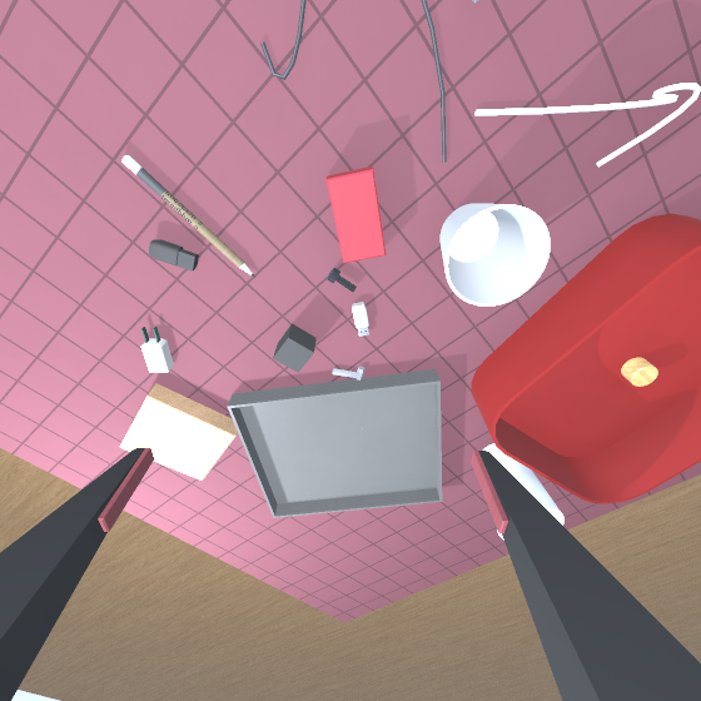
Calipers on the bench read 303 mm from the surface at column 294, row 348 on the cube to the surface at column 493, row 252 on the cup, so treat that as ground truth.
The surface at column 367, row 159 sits 443 mm from the camera.
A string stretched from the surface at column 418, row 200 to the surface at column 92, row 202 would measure 413 mm.
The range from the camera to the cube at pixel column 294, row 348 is 530 mm.
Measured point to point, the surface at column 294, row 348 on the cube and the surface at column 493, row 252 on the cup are 303 mm apart.
